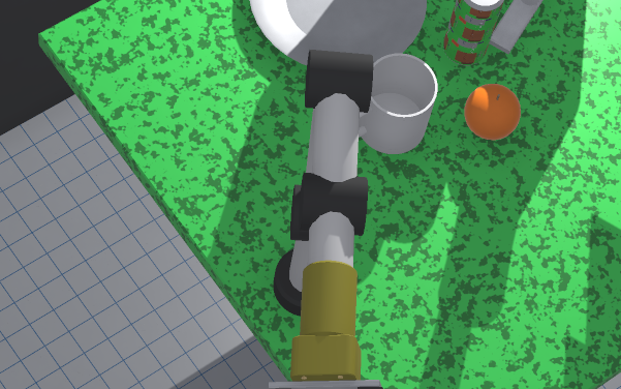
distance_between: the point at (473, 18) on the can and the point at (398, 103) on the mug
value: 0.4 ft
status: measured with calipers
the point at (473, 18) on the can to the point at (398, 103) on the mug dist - 0.4 ft
